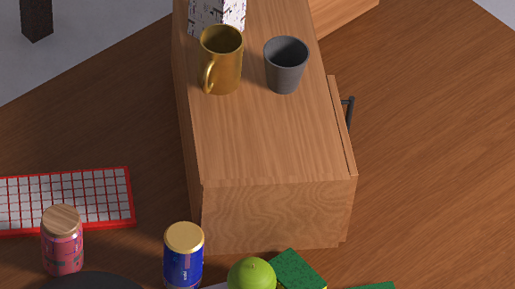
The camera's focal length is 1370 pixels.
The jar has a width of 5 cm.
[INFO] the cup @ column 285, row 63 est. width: 5 cm.
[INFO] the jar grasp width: 5 cm.
